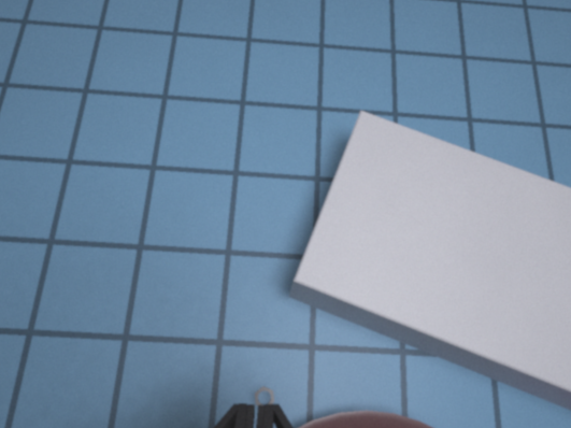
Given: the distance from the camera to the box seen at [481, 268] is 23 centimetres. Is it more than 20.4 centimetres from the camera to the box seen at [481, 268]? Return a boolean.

True

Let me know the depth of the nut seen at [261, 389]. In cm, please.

24.8

